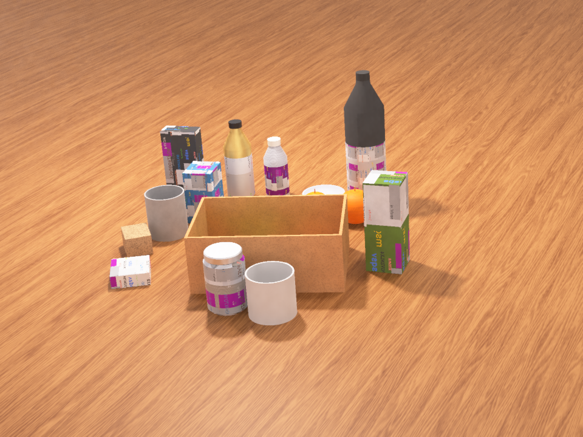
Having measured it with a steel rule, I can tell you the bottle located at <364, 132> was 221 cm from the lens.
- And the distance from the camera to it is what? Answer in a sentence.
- The camera is 221 cm from the bottle located at <364, 132>.
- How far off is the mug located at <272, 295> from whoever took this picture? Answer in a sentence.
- It's 184 cm away.
